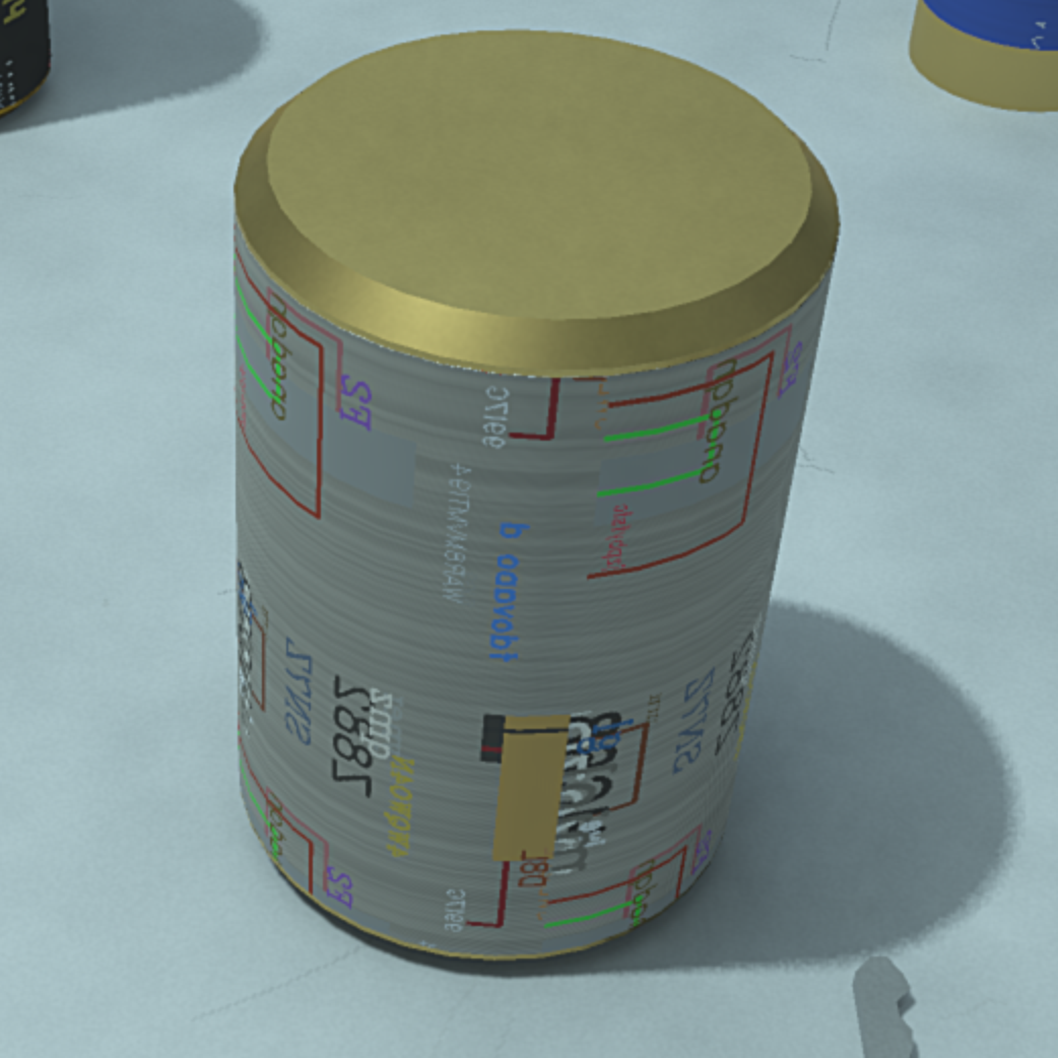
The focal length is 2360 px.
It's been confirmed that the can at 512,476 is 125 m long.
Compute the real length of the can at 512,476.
125 m can't be right. It looks like about 125 millimetres.
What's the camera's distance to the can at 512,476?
~272 millimetres
